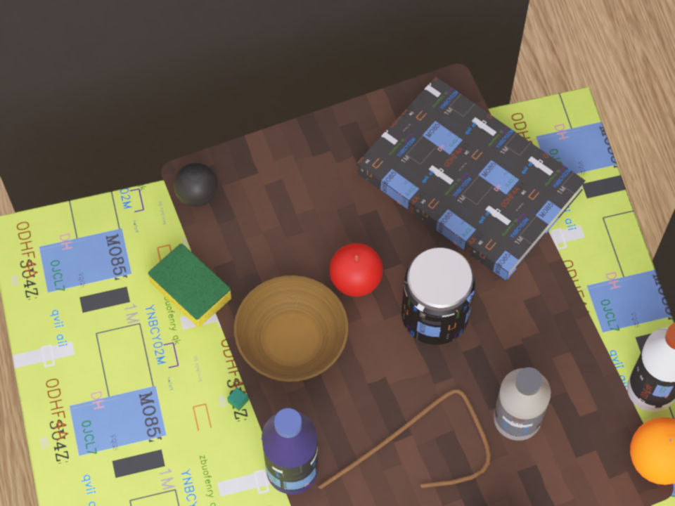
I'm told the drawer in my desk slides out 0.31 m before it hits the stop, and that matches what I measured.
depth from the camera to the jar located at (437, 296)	1.93 m.
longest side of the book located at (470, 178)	0.25 m.
